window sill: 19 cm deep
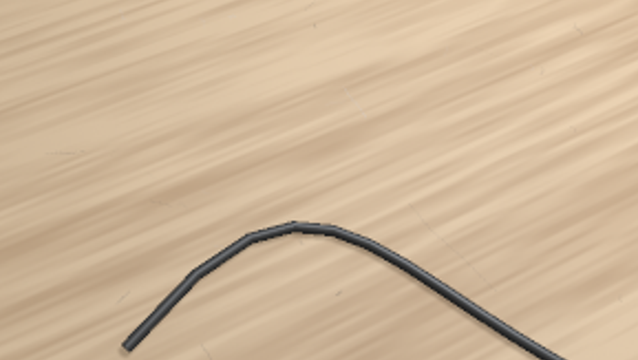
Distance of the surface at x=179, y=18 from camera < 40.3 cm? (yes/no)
Yes.
